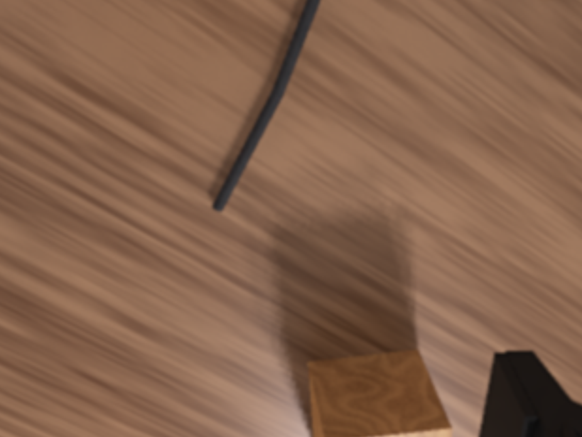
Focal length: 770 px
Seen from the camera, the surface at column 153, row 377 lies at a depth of 27 centimetres.
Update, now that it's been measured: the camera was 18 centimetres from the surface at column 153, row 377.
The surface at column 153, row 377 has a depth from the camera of 18 centimetres.
